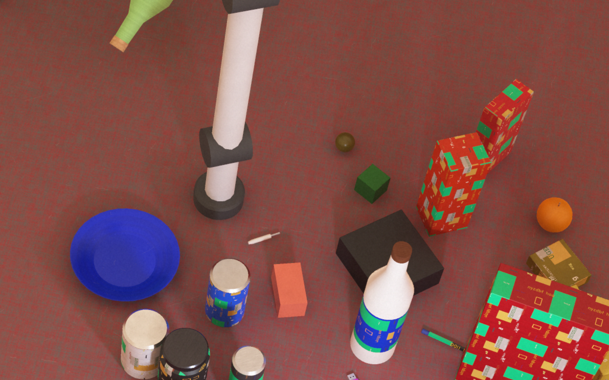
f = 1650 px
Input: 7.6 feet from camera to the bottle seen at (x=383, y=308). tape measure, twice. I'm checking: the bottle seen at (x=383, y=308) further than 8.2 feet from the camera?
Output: No.
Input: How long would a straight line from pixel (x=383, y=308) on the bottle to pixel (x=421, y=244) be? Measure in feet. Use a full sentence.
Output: Going straight from pixel (x=383, y=308) on the bottle to pixel (x=421, y=244) covers 0.8 feet.
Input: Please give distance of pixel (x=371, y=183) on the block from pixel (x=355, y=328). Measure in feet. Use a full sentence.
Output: The straight-line distance between pixel (x=371, y=183) on the block and pixel (x=355, y=328) is 0.9 feet.
